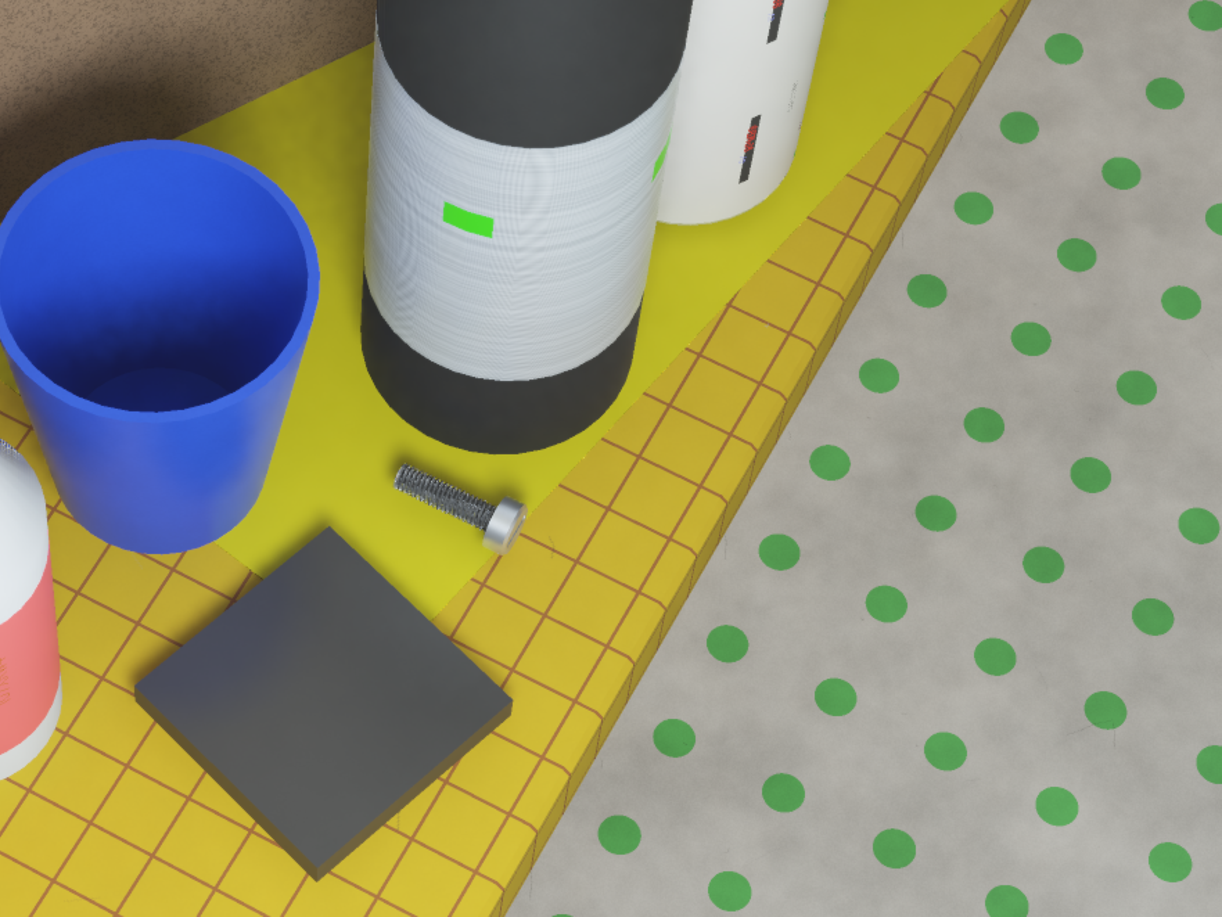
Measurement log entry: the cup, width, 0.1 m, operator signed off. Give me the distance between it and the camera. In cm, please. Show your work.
Real size ≈ 10.0 cm (as stated)
Edge pixels: (20, 396), (319, 282)
Apparent size = √((319 - 20)² + (396 - 282)²) = 320 px
Focal length ≈ 3930 px
Distance from the camera = focal length · real size / apparent size = 3930 · 10.0 / 320 = 122.8 cm
